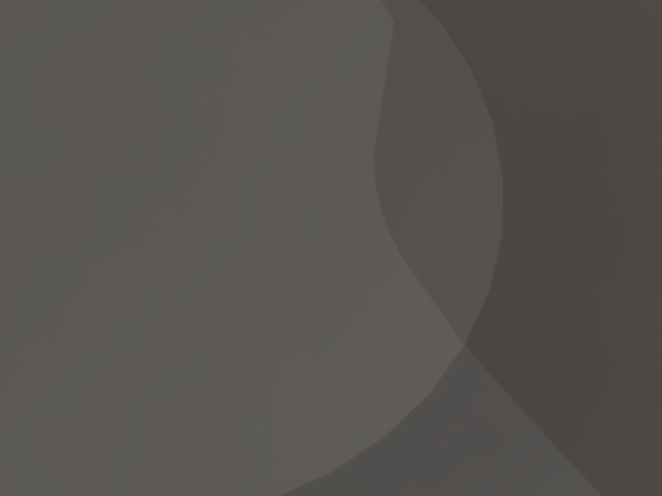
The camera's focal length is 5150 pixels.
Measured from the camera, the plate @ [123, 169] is 96.4 centimetres away.
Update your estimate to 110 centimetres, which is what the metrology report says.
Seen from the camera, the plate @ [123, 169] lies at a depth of 110 centimetres.
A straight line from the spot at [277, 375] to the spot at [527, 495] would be 6.2 centimetres long.
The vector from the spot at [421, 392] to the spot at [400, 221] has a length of 4.2 centimetres.
